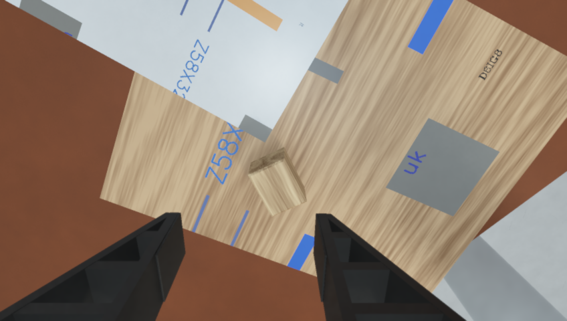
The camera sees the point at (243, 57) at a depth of 23.1 centimetres.
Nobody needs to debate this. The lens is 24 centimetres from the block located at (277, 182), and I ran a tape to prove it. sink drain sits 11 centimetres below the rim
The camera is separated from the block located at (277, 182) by 24 centimetres.
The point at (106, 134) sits 25.6 centimetres from the camera.
